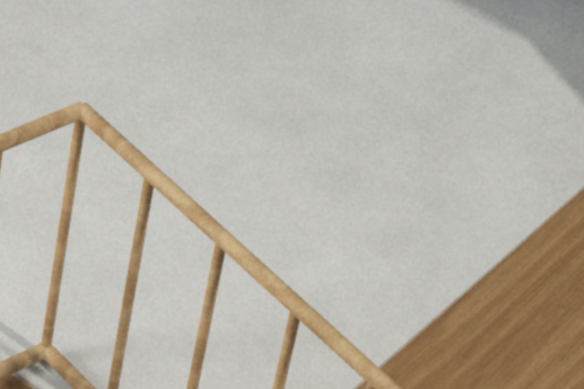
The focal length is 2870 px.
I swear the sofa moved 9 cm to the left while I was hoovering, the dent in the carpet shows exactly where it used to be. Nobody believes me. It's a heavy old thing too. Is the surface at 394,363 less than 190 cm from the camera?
yep

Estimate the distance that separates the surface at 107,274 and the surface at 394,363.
16 cm

